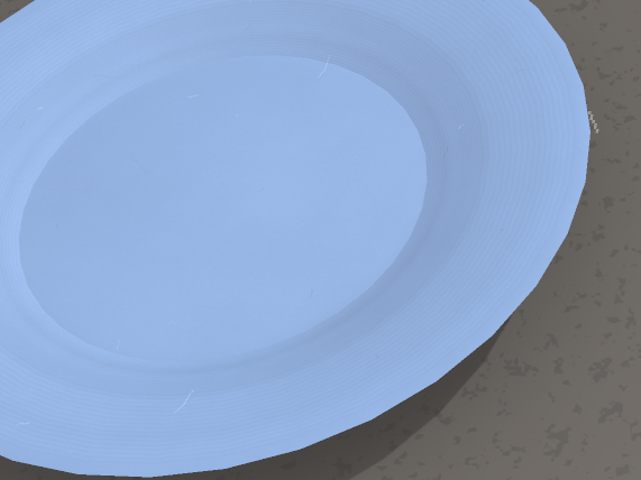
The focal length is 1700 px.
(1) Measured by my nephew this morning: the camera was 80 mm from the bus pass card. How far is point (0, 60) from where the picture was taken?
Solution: 441 mm
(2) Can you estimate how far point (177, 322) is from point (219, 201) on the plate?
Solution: 37 mm
